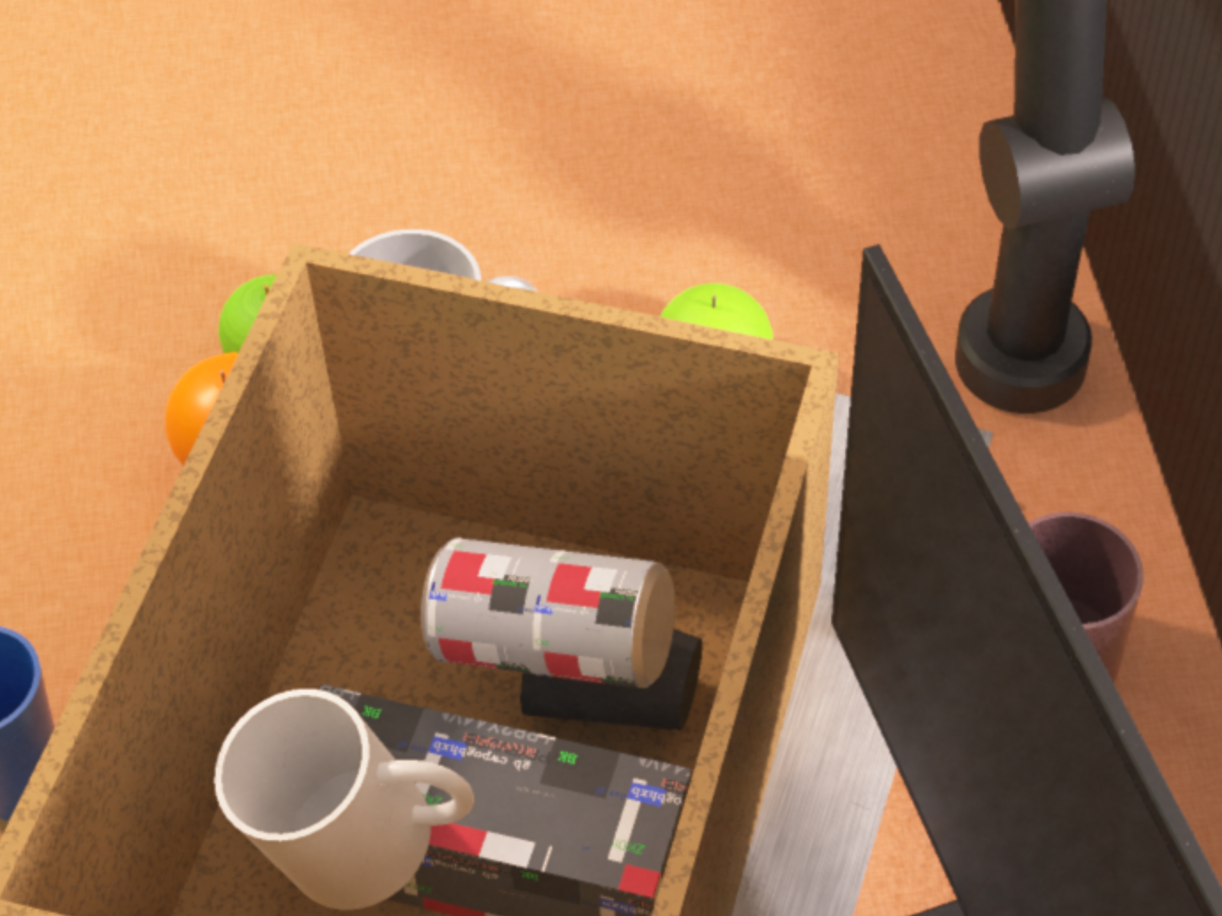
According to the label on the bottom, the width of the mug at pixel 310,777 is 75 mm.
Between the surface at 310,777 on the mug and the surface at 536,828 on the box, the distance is 119 mm.
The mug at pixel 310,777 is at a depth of 1201 mm.
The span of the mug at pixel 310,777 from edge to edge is 75 mm.
